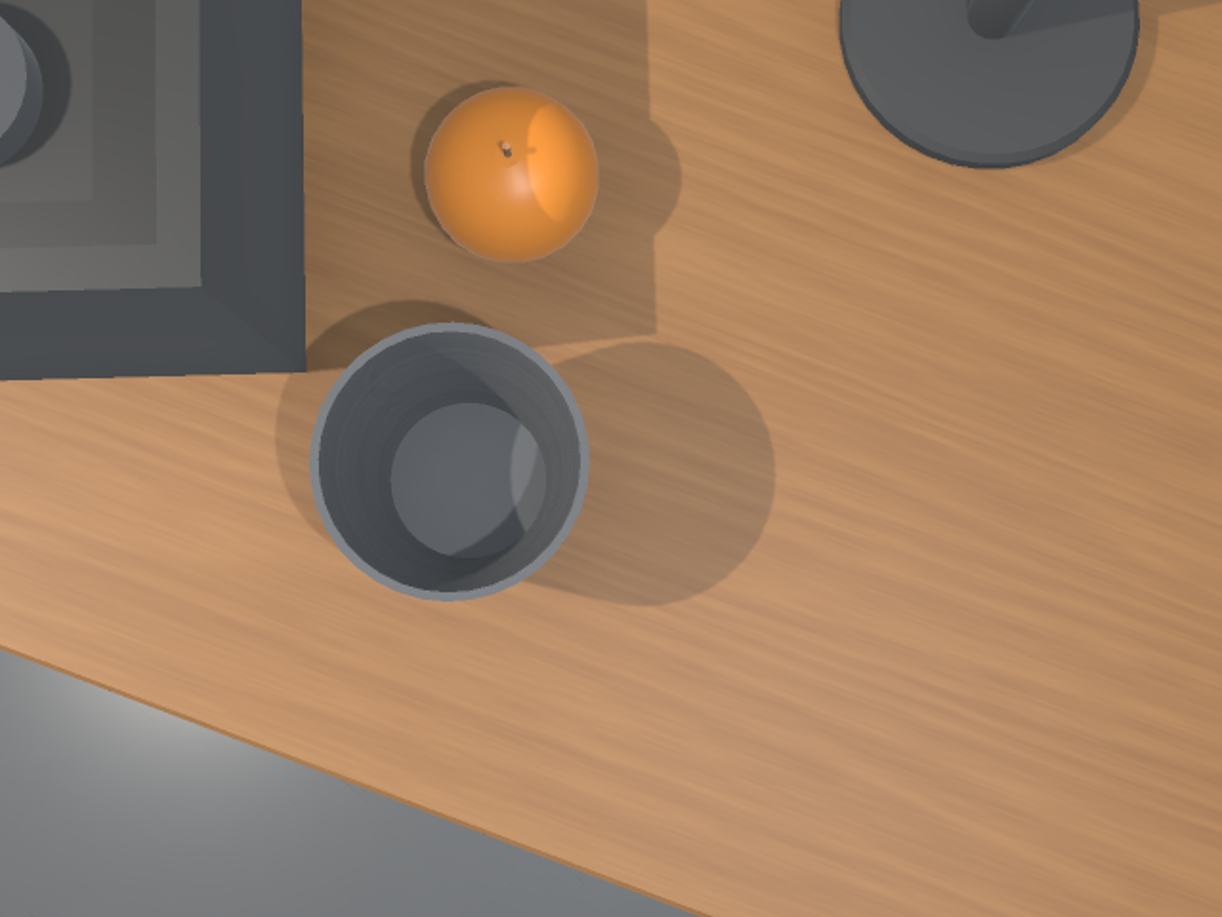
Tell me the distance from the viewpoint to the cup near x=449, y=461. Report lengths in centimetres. 63.7 cm
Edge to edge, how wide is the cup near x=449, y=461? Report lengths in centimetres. 9.1 cm
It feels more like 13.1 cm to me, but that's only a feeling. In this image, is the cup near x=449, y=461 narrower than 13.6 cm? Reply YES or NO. YES
